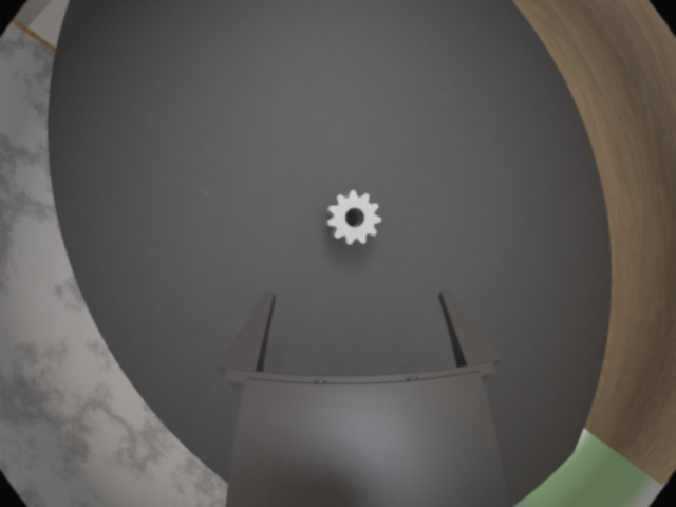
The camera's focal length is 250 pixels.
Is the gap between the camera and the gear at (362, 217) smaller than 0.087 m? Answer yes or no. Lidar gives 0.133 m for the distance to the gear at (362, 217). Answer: No
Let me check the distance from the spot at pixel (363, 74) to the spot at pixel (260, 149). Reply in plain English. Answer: The segment joining the spot at pixel (363, 74) and the spot at pixel (260, 149) has a length of 0.086 m.
